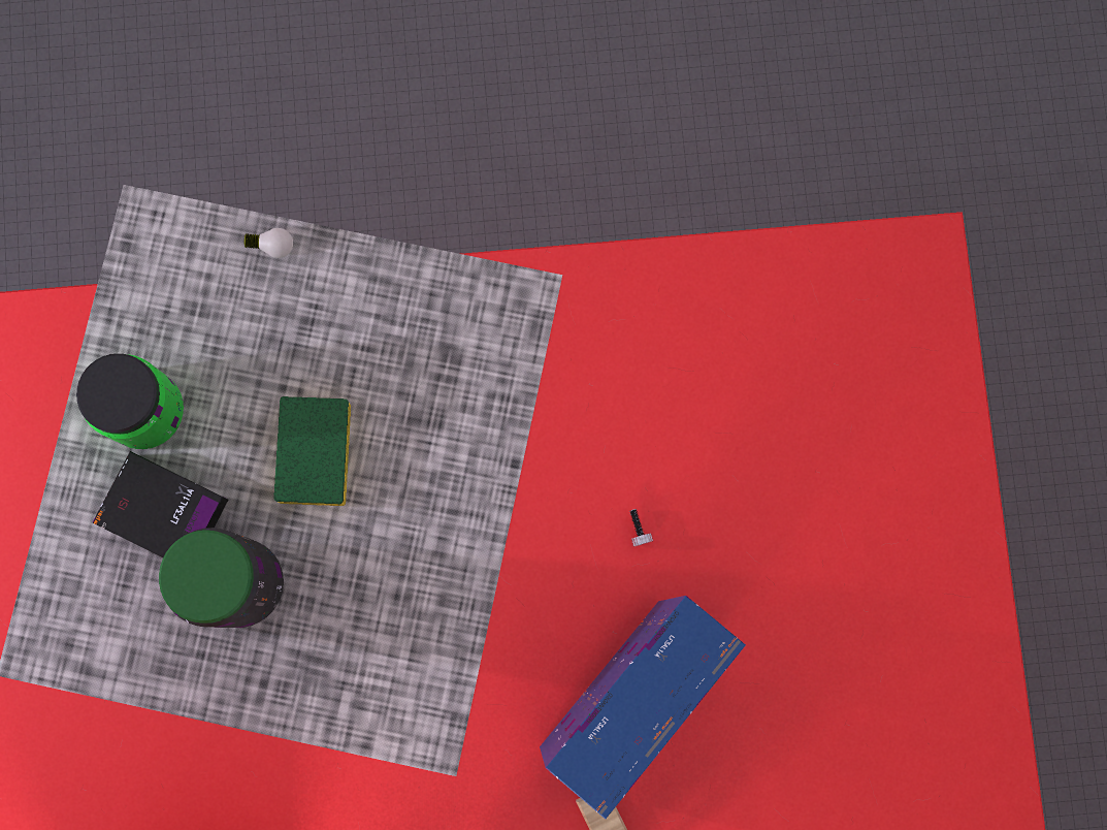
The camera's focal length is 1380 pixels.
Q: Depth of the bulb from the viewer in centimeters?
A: 128.3 cm
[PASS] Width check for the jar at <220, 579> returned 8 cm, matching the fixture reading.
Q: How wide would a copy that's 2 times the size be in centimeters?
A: 16 cm
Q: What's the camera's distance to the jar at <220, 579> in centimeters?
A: 113 cm
